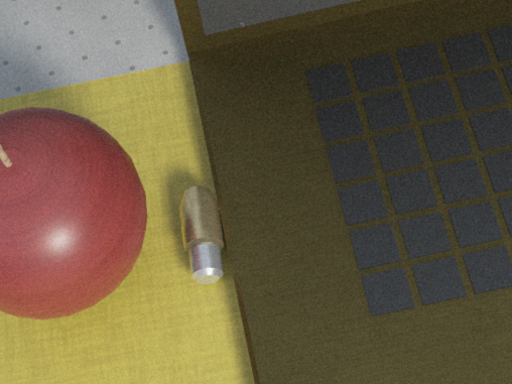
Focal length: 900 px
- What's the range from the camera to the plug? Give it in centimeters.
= 34.1
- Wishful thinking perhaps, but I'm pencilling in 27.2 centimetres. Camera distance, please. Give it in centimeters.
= 34.1
